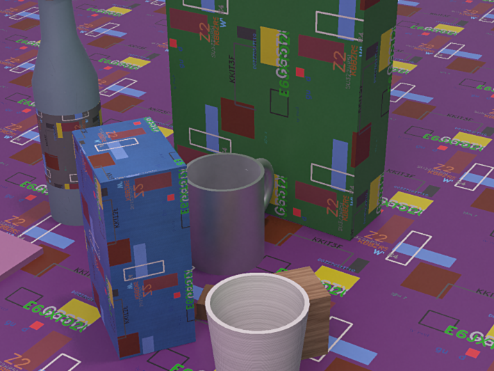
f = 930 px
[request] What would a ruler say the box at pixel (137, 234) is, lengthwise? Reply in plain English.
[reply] It comes to about 7 in.
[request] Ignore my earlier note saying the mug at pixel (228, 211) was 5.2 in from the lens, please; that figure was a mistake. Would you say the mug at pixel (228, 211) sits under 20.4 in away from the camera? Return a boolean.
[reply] False
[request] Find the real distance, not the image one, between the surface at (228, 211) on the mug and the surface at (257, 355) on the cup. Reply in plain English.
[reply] It's about 8.5 in.
